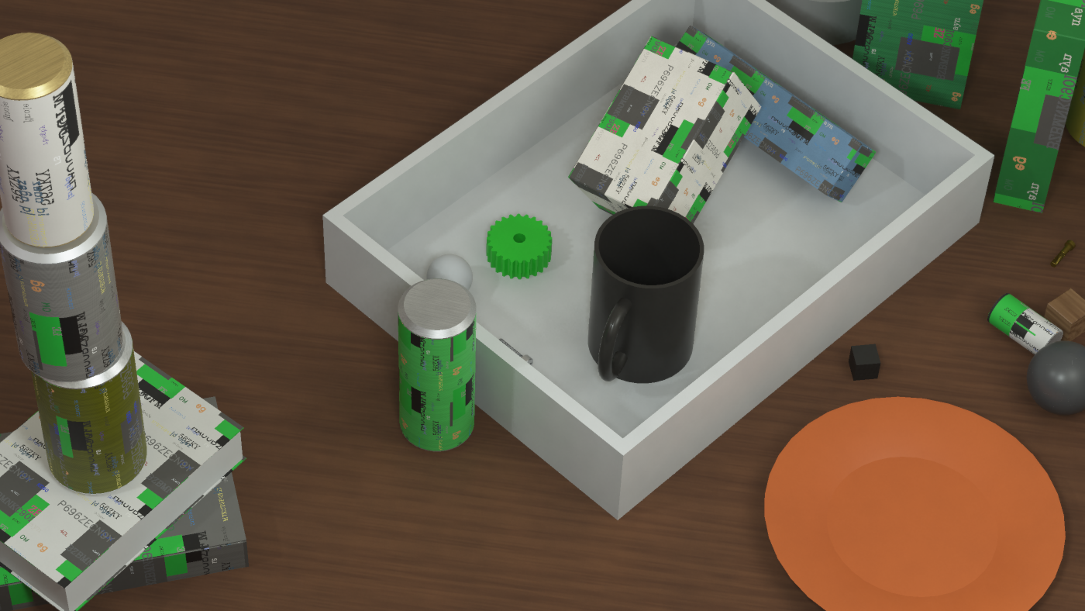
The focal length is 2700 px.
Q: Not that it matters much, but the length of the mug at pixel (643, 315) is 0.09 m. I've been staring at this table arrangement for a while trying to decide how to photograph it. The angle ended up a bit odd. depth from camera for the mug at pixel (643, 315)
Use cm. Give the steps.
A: Physical size = 9.0 cm, as given
Edges: (639, 382), (652, 206)
Apparent size = sqrt((652 - 639)^2 + (382 - 206)^2) = 176 px
Distance from the camera = focal length * physical size / apparent size = 2700 * 9.0 / 176 = 138.1 cm
